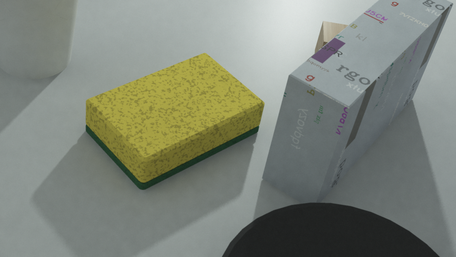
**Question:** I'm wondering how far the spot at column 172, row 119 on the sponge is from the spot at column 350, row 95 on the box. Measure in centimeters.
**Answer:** 12 cm.

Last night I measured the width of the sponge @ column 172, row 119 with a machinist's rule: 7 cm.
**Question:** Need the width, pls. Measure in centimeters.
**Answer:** 7 cm.

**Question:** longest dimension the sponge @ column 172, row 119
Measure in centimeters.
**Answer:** 10 cm.

